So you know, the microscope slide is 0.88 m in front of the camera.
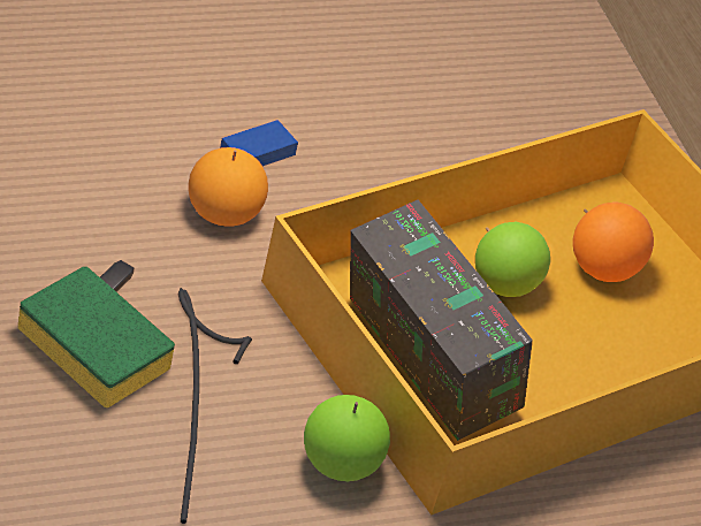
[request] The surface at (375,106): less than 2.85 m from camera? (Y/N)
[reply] Y
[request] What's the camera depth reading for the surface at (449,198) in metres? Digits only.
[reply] 1.75
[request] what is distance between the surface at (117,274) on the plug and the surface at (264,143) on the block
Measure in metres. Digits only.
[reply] 0.21
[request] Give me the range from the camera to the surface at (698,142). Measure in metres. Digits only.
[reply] 2.92
